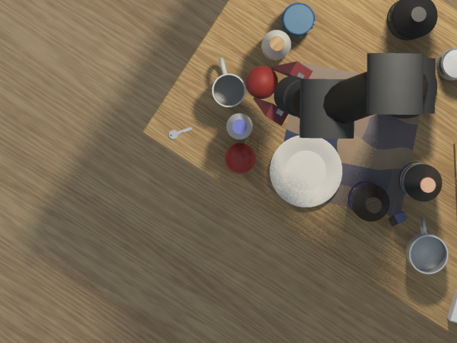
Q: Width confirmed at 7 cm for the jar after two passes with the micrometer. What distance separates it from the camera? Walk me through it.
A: Real size ≈ 7.0 cm (from the question)
Edges: (285, 32), (310, 7)
Apparent size = sqrt((310 - 285)^2 + (32 - 7)^2) = 35 px
Focal length ≈ 2340 px
Depth = focal length * real size / apparent size = 2340 * 7.0 / 35 = 468.0 cm
